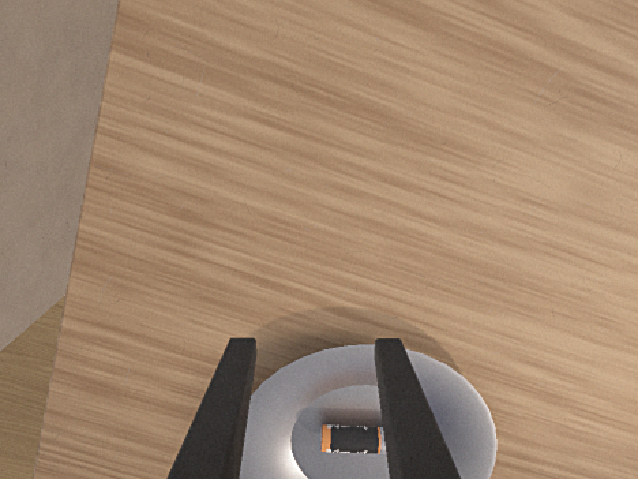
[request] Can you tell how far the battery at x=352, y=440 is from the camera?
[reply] Estimated at 26 centimetres.
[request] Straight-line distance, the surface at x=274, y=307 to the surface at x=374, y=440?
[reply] Approximately 9 centimetres.
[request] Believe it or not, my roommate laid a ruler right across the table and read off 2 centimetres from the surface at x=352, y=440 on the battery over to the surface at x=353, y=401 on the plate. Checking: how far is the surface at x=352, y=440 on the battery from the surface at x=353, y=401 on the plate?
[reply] It comes to 2 centimetres.
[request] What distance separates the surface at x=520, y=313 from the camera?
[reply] That's 24 centimetres.
